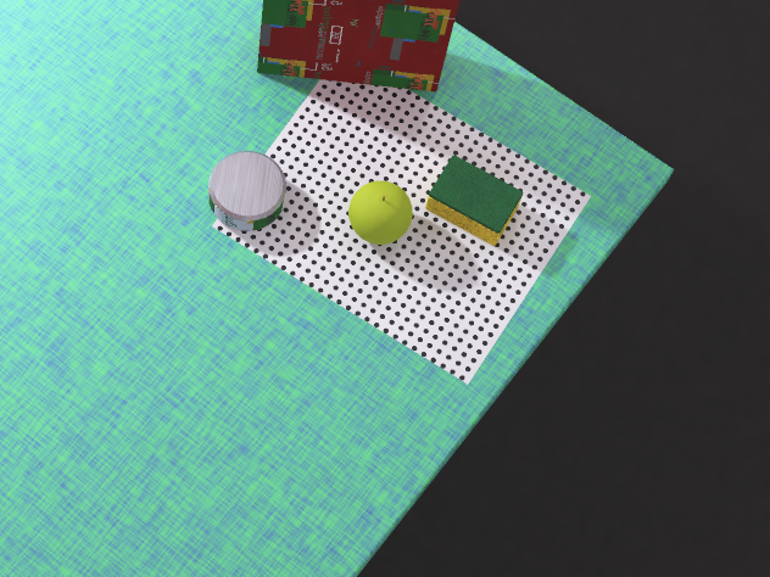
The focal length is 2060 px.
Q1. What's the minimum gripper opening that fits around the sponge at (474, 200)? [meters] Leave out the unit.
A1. 0.09

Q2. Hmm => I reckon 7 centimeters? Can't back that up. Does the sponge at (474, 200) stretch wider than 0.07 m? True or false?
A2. True.

